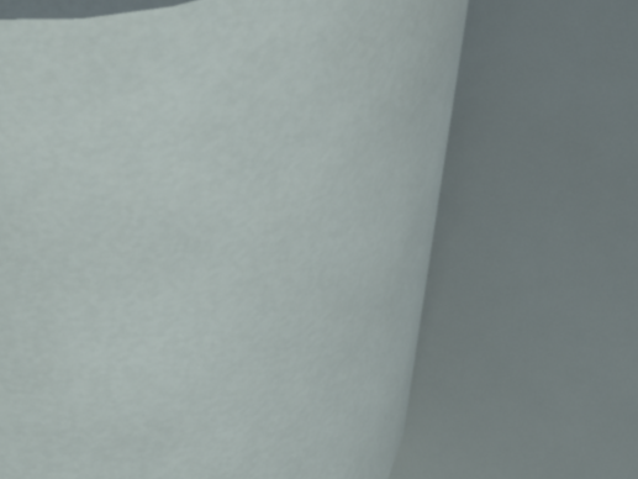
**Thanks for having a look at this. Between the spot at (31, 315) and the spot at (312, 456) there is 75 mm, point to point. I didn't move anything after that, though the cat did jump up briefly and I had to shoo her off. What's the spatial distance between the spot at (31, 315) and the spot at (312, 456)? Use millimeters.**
Using the given value, 75 mm.

